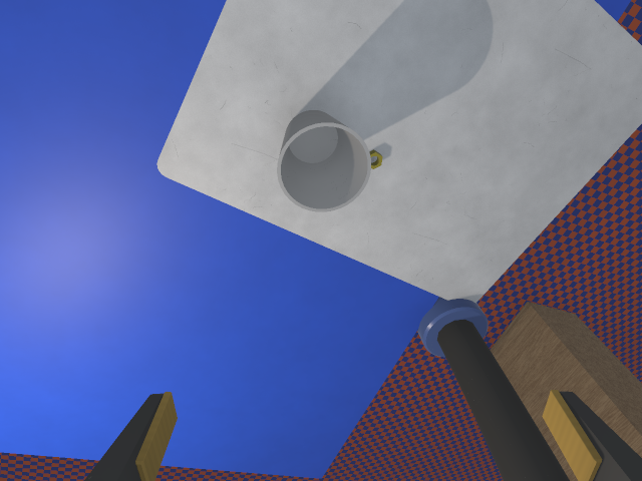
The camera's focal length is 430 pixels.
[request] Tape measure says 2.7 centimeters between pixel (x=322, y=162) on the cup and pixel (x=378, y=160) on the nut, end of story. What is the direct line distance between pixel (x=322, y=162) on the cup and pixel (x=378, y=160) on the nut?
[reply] It comes to 2.7 centimeters.
